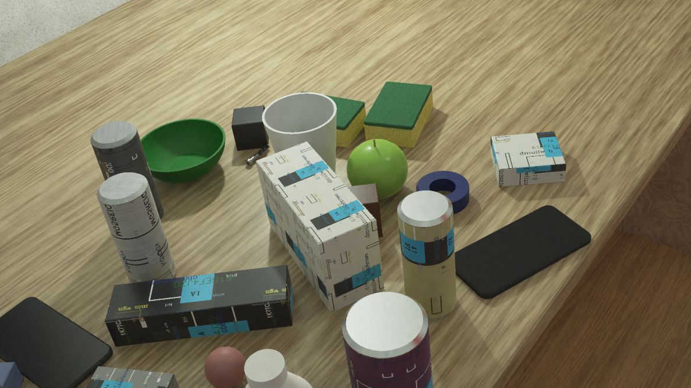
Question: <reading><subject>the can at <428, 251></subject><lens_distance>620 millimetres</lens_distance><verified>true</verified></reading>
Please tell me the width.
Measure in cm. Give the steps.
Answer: Distance ≈ 62.0 cm, as given
Edges: (401, 256), (454, 252)
Size in pixels = √((454 - 401)² + (256 - 252)²) = 53 px
Focal length ≈ 790 px
Physical size = distance · size in pixels / focal length = 62.0 · 53 / 790 = 4.2 cm
